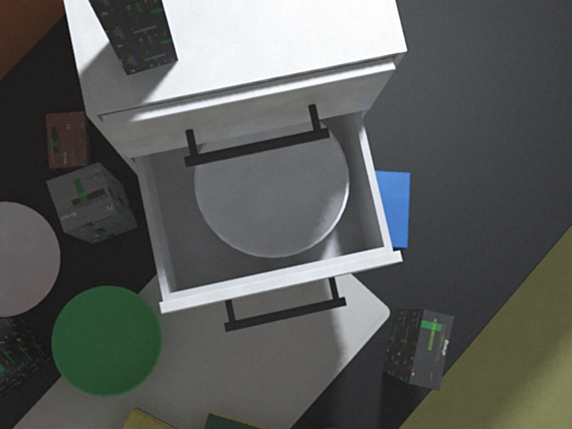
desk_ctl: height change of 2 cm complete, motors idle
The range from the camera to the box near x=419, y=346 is 96.2 cm.
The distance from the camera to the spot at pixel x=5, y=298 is 111.1 cm.
